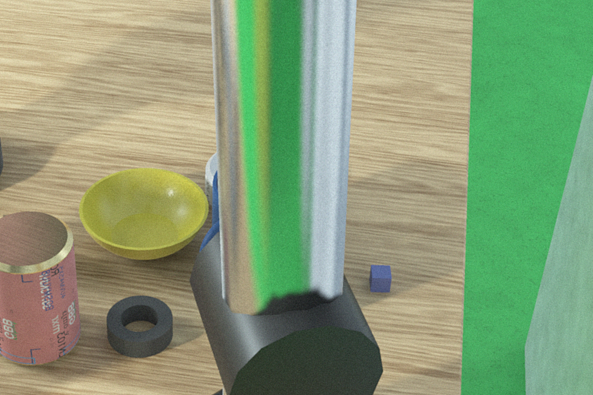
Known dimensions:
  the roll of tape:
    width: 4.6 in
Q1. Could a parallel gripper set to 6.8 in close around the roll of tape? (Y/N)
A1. Y

